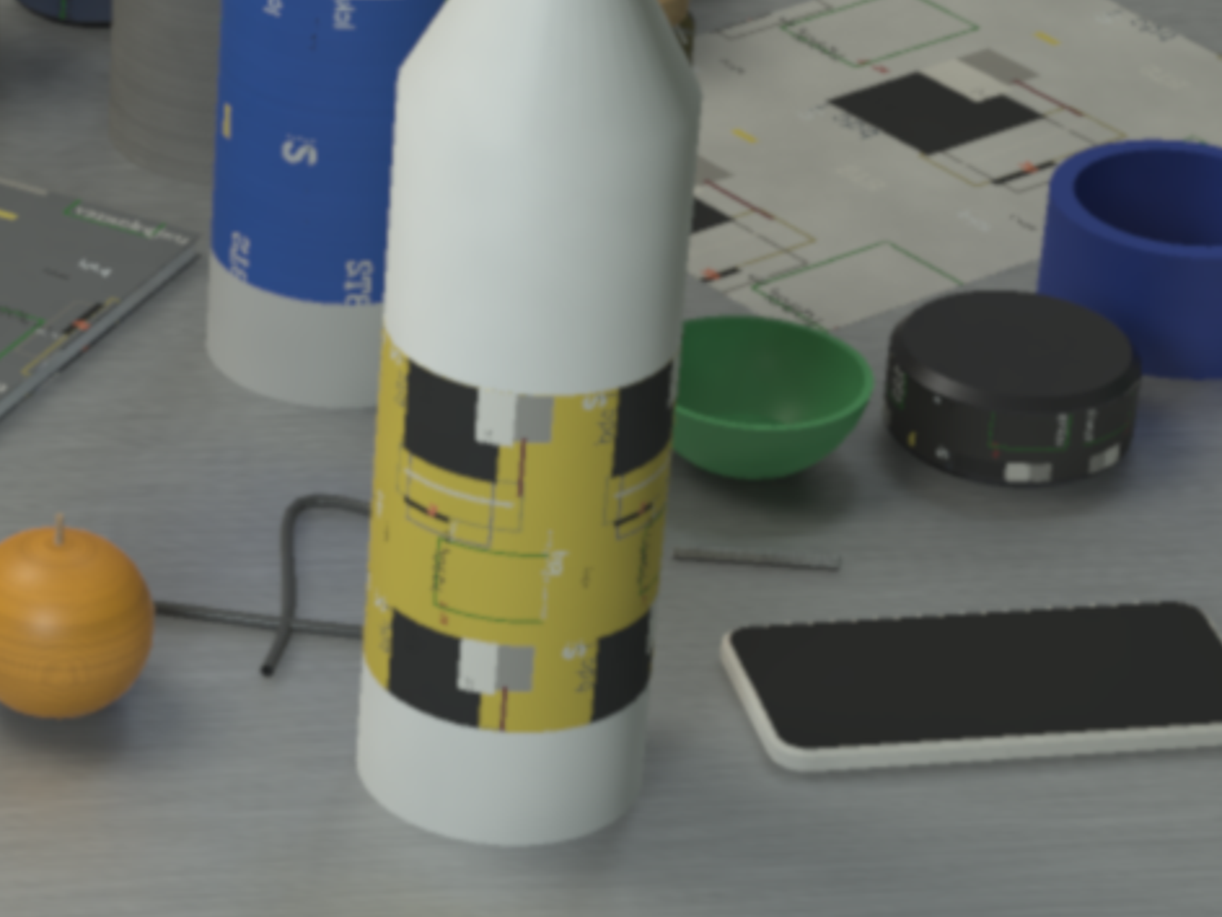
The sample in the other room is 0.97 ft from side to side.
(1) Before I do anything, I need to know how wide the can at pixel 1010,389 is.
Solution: 0.3 ft or so.
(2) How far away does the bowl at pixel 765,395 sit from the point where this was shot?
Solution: That's 6.5 ft.
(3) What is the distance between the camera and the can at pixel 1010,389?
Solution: Looks like 6.3 ft.
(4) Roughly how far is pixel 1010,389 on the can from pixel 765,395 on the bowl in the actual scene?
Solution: 0.3 ft or so.
